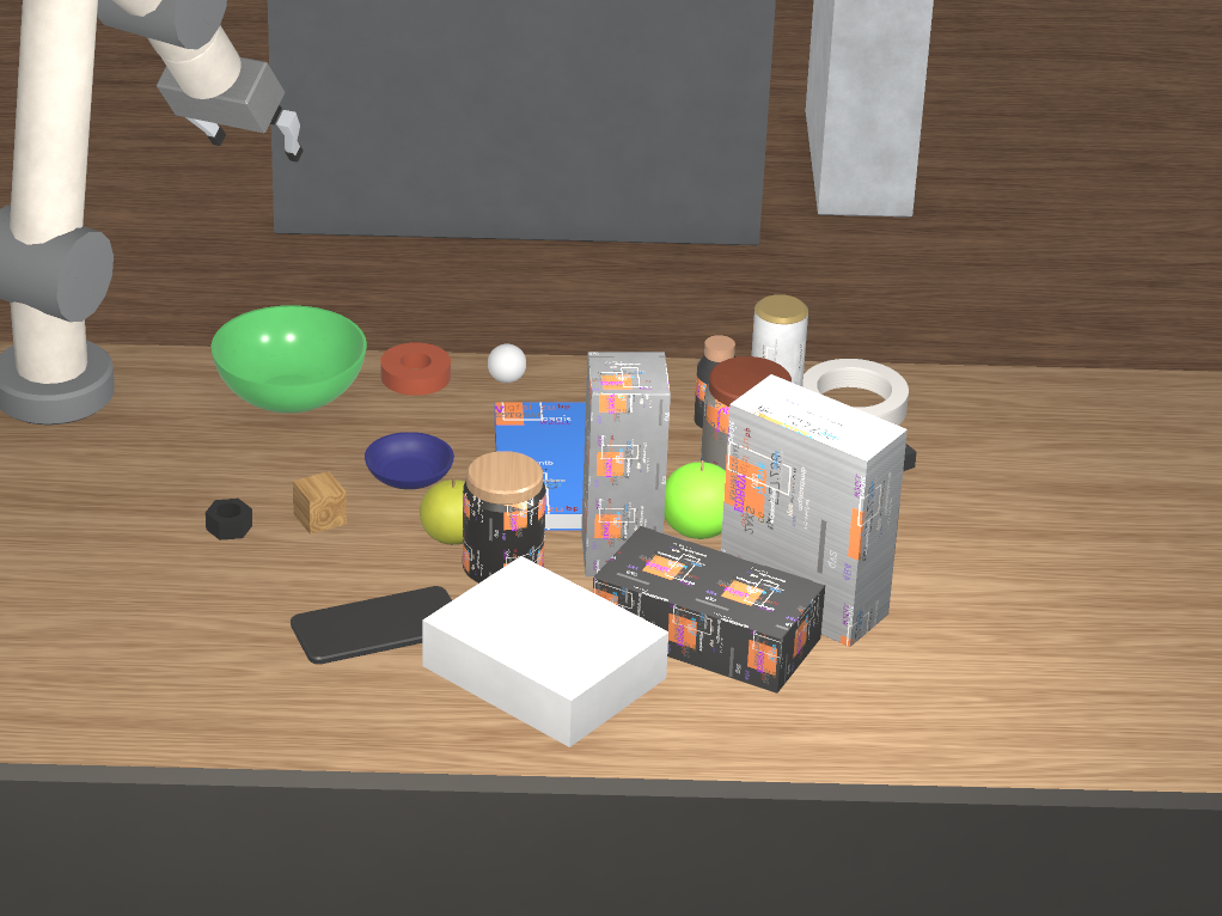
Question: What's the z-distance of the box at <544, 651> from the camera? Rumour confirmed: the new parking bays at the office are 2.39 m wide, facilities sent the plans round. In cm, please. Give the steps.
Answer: Real size: about 18.7 cm
Edge pixels: (455, 599), (636, 699)
Size in pixels = sqrt((636 - 455)^2 + (699 - 599)^2) = 207 px
Focal length: about 3210 px
Distance = focal length * real size / size in pixels = 3210 * 18.7 / 207 = 290.0 cm
